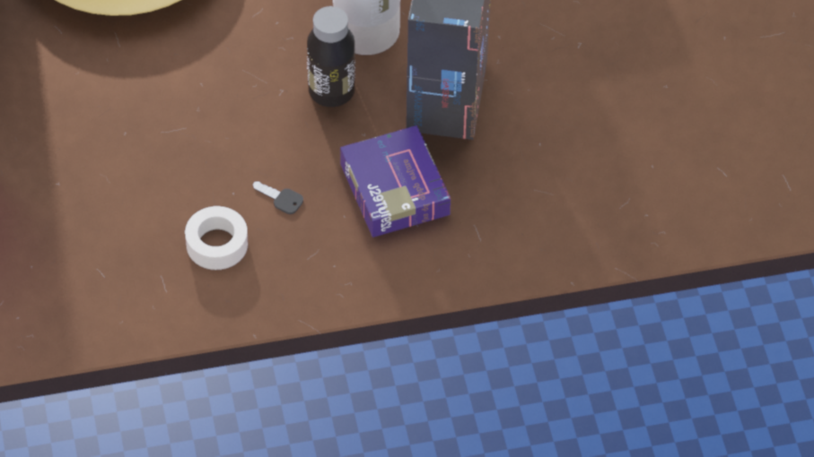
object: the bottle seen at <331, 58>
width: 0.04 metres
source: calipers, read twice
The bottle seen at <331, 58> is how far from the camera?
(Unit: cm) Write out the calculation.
Physical size ~ 4.0 cm (your figure)
Endpoints: (307, 56), (354, 56)
Apparent size = 354 - 307 = 47 px
Focal length ~ 2860 px
Distance from the camera = focal length * physical size / apparent size = 2860 * 4.0 / 47 = 243.4 cm
